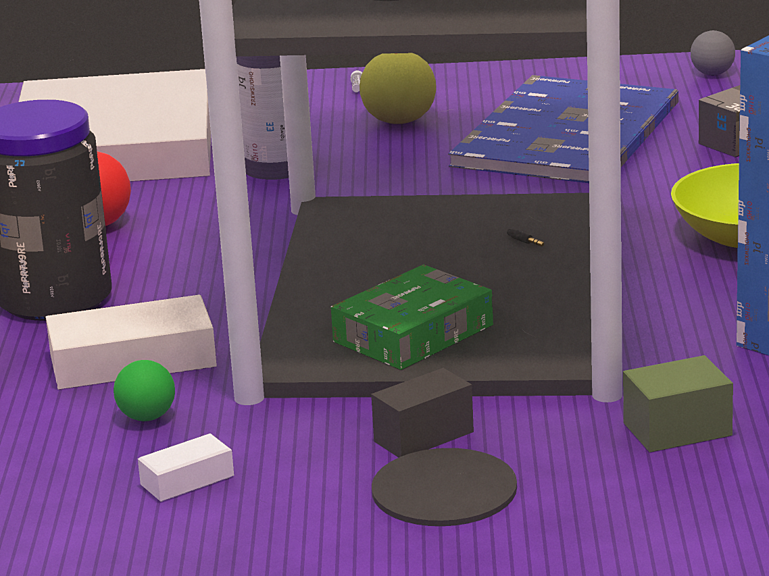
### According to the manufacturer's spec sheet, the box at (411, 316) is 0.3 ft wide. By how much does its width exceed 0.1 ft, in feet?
0.2 ft.

